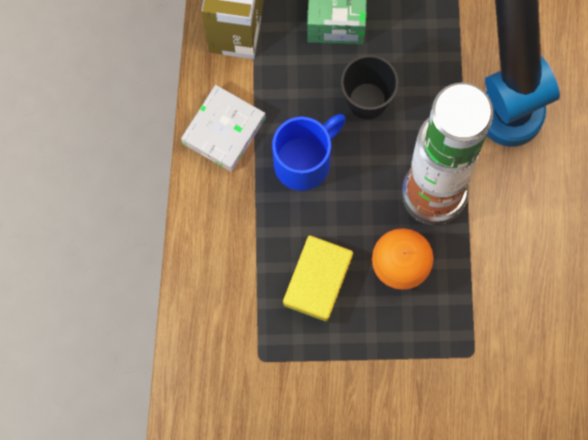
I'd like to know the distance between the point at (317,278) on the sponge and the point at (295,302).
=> roughly 0.04 metres
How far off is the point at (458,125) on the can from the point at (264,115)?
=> roughly 0.43 metres
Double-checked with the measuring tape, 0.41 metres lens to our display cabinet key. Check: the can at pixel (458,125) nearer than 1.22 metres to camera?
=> no
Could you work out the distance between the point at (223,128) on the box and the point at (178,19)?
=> roughly 0.77 metres
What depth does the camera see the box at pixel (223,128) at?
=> roughly 2.13 metres
